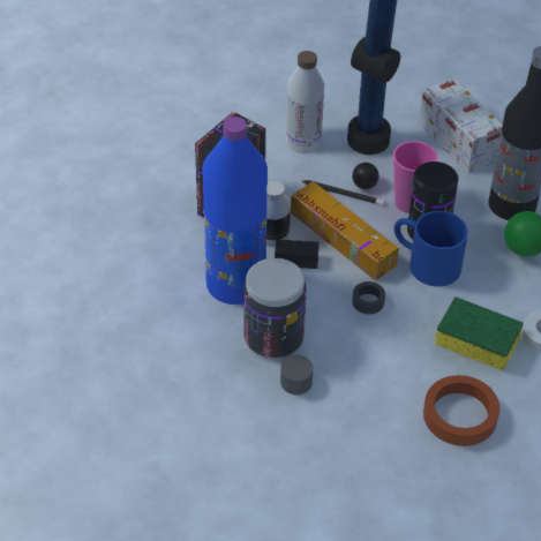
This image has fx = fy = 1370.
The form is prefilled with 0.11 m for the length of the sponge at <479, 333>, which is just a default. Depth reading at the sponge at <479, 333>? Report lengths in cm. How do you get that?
Real size ≈ 11.0 cm
Opposite edges: (442, 318), (515, 347)
Size in pixels = √((515 − 442)² + (347 − 318)²) = 79 px
Distance = focal length × real size ÷ size in pixels = 1370 × 11.0 ÷ 79 = 190.8 cm
